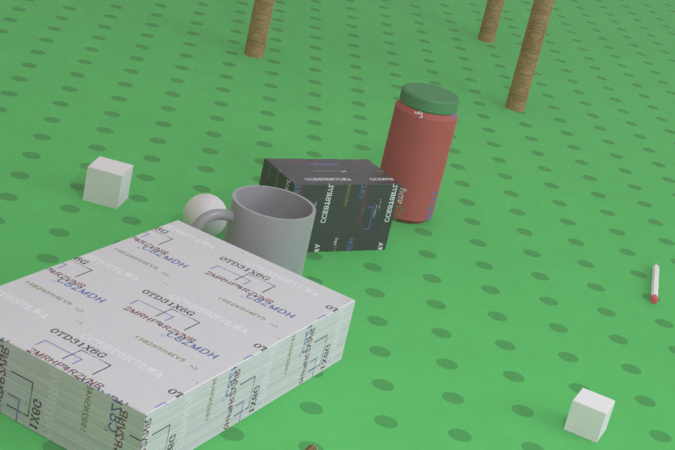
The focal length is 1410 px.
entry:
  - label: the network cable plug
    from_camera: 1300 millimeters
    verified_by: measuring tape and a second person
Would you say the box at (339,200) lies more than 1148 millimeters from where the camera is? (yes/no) Yes.
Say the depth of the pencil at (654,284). About 1478 millimeters.
